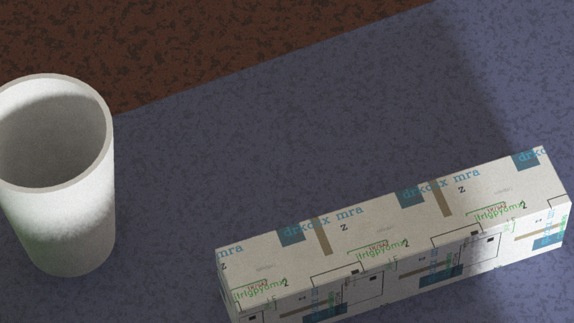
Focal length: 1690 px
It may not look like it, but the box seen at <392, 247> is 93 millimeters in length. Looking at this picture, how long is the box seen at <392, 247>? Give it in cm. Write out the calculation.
Physical size ≈ 9.3 cm, as given
There's nothing to calculate: the length is 9.3 cm.
